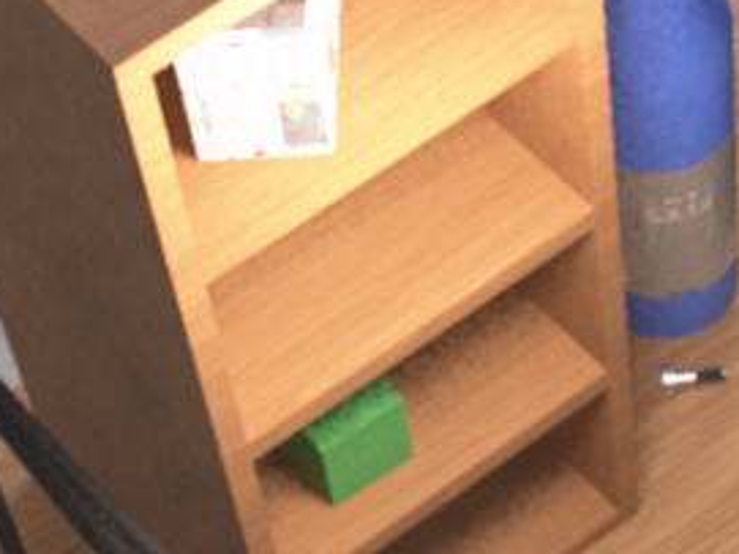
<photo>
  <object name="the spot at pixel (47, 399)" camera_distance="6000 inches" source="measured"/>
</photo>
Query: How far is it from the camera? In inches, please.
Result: I think there's been a mix-up: it looks like 61.8 inches, not 6000 inches.
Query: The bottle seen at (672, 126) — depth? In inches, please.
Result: about 59.6 inches
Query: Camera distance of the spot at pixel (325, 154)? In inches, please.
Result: about 48.2 inches
